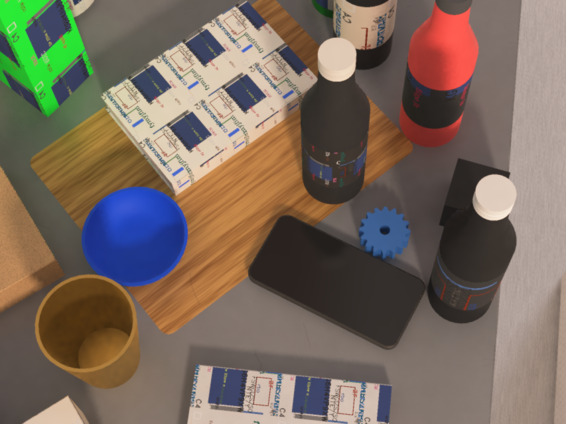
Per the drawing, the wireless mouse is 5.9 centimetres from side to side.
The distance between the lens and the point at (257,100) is 110.3 centimetres.
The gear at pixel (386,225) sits 106.1 centimetres from the camera.
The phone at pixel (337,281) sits 105 centimetres from the camera.
